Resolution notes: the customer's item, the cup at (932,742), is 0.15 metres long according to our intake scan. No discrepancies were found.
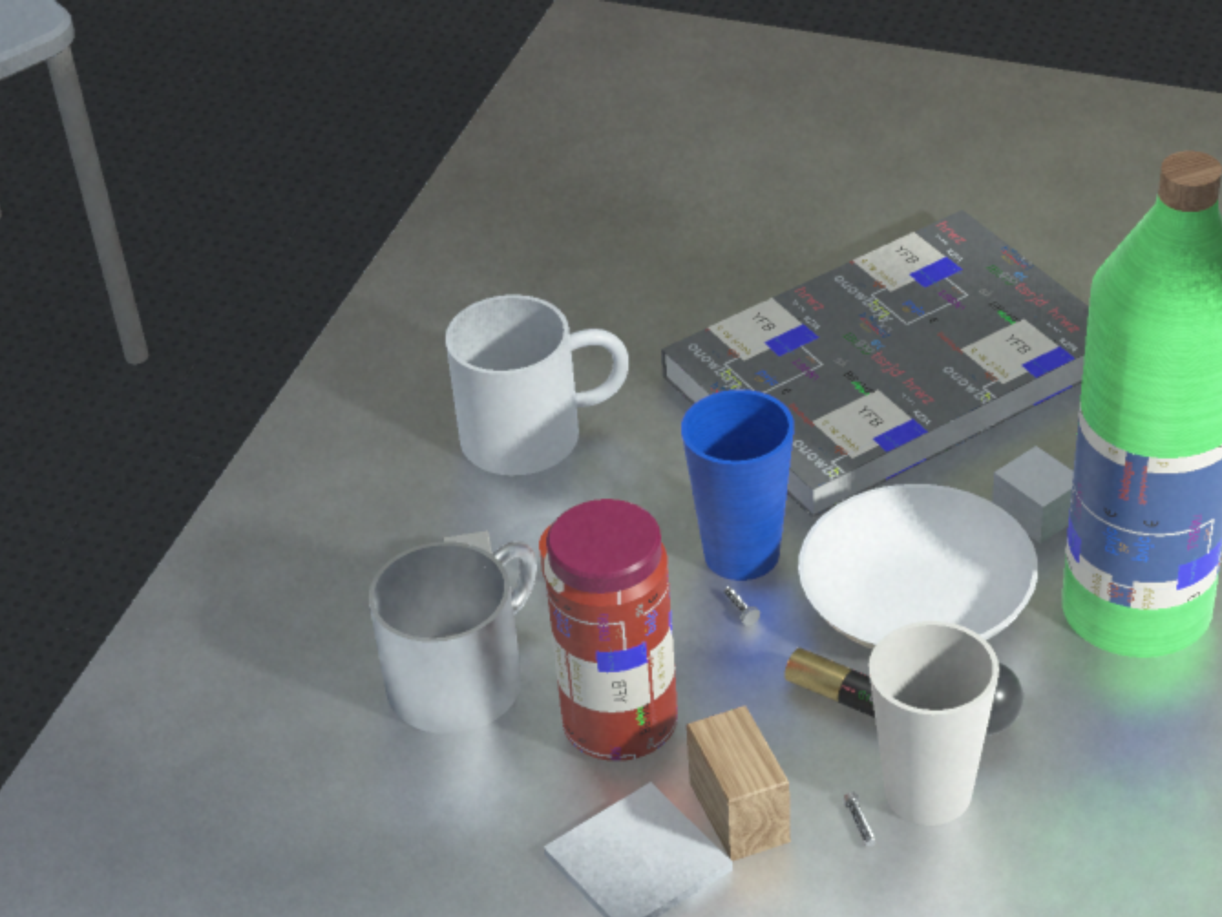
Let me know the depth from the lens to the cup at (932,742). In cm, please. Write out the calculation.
Physical size ~ 15.0 cm, as given
Edges: (934, 621), (934, 824)
Size in pixels = 824 - 621 = 203 px
Focal length ~ 2490 px
Depth = focal length * physical size / size in pixels = 2490 * 15.0 / 203 = 184.0 cm
